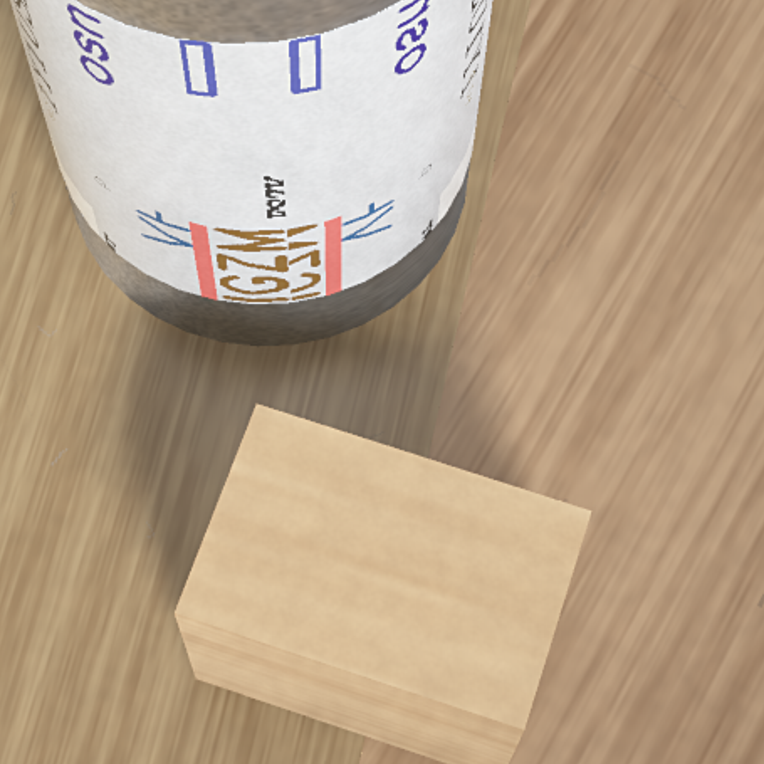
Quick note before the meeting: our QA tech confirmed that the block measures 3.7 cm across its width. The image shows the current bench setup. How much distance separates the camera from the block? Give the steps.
Physical size = 3.7 cm (given)
Edge pixels: (208, 533), (549, 647)
Size in pixels = √((549 - 208)² + (647 - 533)²) = 360 px
Focal length ≈ 1750 px
Depth = focal length × physical size / size in pixels = 1750 × 3.7 / 360 = 18.0 cm
